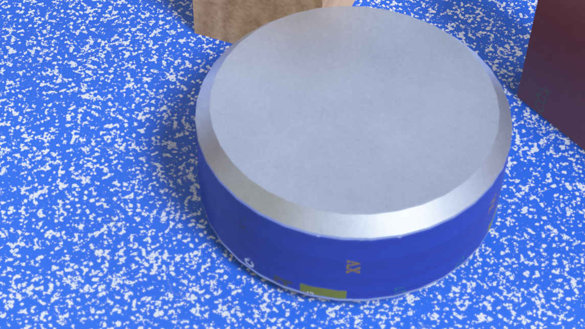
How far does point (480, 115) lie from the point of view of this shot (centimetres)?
Around 32 centimetres

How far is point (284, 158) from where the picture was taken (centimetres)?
Around 30.9 centimetres

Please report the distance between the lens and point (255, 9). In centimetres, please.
Around 37.3 centimetres

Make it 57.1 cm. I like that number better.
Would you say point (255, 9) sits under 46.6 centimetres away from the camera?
Yep

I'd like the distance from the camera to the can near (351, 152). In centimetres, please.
Around 31.1 centimetres

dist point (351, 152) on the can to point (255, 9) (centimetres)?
Around 8.1 centimetres

